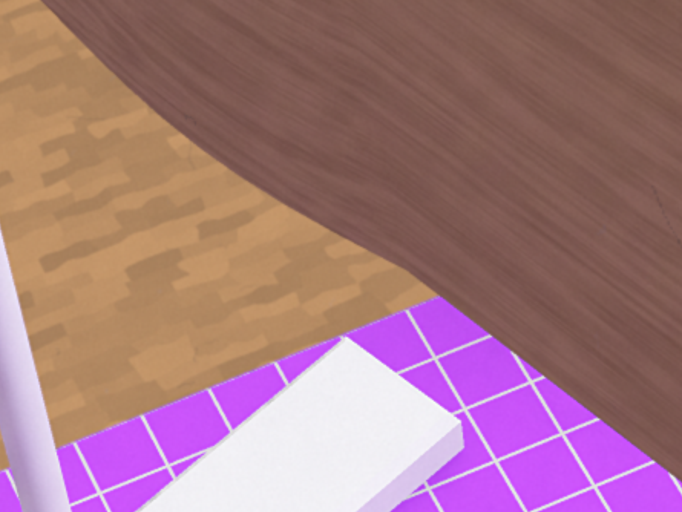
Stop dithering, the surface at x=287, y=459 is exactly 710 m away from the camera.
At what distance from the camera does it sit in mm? 710 m can't be right. It looks like about 710 mm.
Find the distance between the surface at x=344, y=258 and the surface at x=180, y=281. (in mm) 82 mm.
